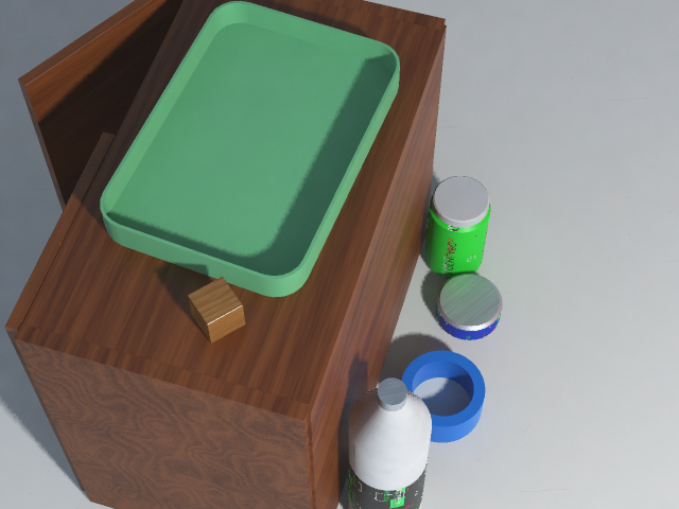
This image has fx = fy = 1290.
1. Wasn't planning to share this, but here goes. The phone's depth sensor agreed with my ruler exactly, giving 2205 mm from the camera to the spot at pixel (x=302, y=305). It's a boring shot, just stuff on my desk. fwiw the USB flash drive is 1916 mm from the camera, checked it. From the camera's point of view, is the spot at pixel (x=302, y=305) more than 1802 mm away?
yes
